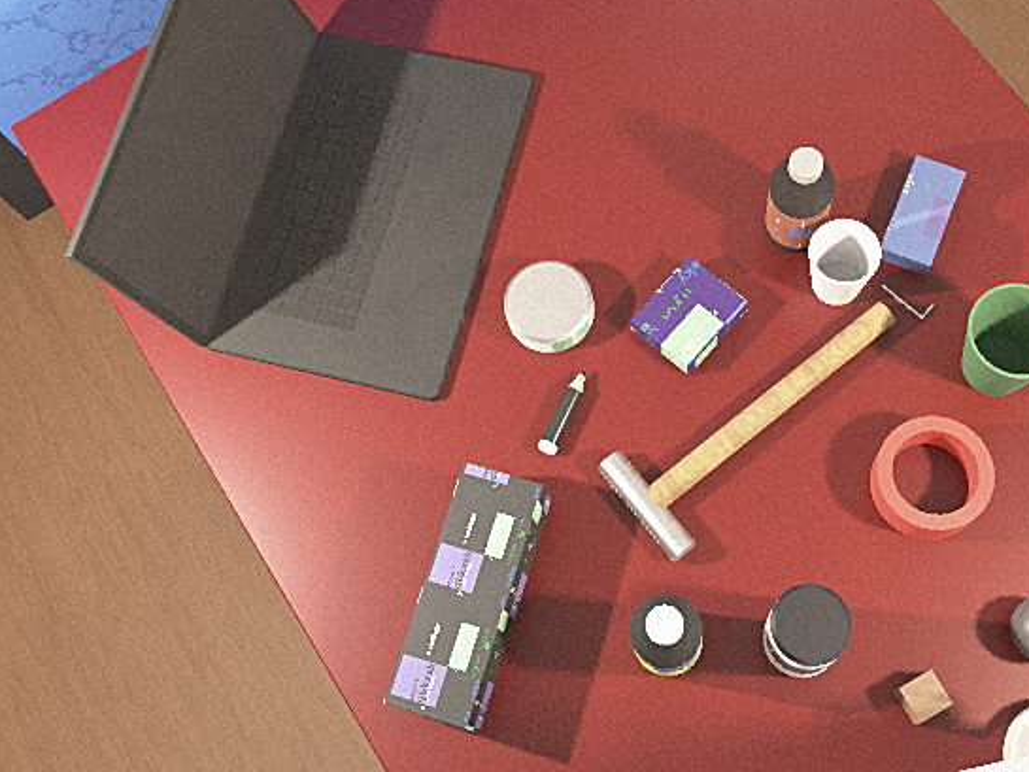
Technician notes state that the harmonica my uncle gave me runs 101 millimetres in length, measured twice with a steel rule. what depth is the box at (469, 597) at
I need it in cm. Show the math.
Actual size ~ 21.5 cm
Opposite edges: (430, 718), (511, 476)
Apparent size = sqrt((511 - 430)**2 + (718 - 476)**2) = 255 px
Focal length ~ 1350 px
Depth = focal length * actual size / apparent size = 1350 * 21.5 / 255 = 113.8 cm
